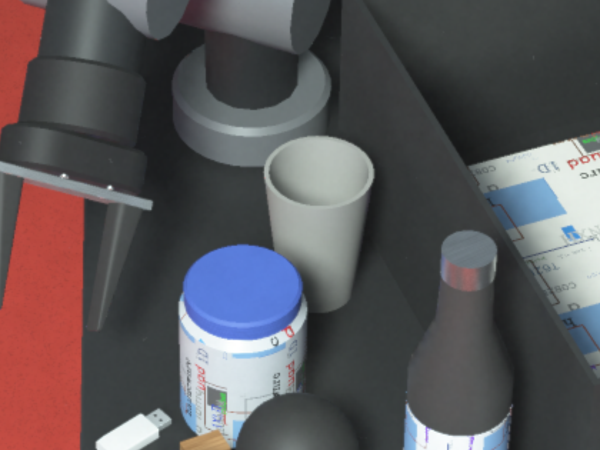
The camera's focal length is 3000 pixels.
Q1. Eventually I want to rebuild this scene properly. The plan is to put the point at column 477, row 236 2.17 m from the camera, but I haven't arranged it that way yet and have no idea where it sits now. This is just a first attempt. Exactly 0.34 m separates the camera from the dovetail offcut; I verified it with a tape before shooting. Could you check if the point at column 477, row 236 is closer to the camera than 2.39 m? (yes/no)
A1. yes

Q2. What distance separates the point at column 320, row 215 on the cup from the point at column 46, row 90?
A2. Approximately 0.19 m.

